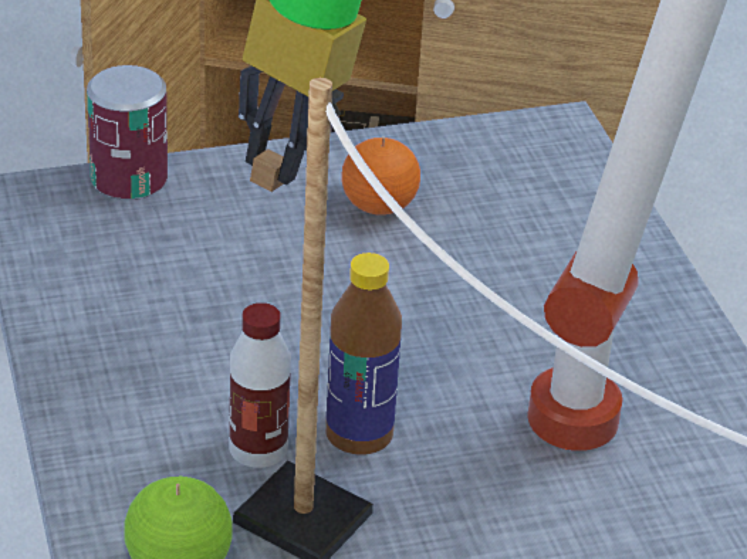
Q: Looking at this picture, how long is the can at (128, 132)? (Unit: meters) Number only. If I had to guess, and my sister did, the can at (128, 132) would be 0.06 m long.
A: 0.13
